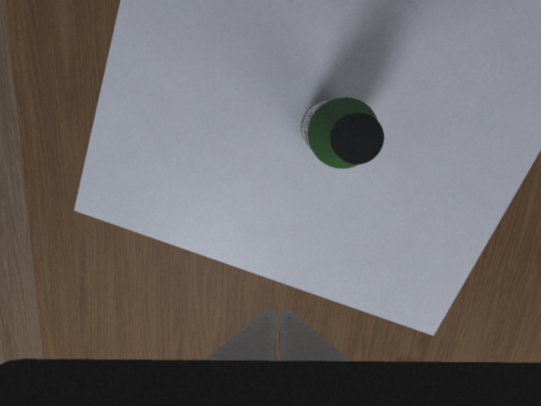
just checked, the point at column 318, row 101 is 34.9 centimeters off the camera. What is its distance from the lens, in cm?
34.9 centimeters
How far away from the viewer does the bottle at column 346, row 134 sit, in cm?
about 20.1 centimeters
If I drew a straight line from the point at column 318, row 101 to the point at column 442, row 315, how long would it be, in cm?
about 29.1 centimeters
